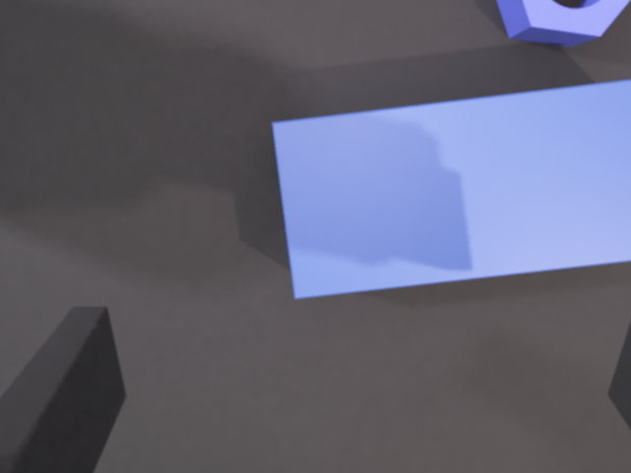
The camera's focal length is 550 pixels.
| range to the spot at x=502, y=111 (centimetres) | 13.8 |
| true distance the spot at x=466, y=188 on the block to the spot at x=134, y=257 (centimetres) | 10.3 |
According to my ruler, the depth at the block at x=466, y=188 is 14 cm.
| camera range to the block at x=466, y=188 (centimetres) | 14 |
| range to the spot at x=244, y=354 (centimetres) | 17.6 |
